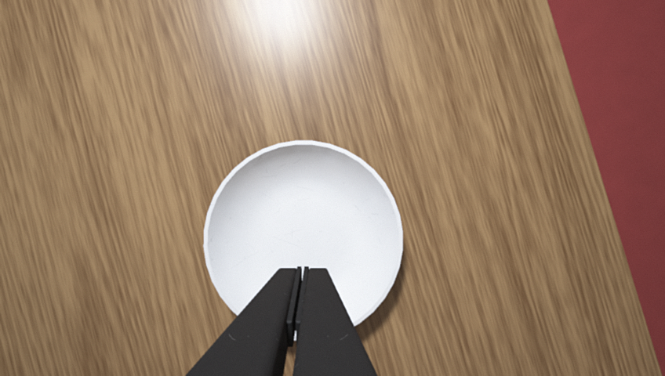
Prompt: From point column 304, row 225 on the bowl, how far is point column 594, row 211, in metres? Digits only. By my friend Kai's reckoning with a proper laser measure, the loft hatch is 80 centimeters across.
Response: 0.243

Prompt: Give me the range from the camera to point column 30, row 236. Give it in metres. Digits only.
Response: 0.316

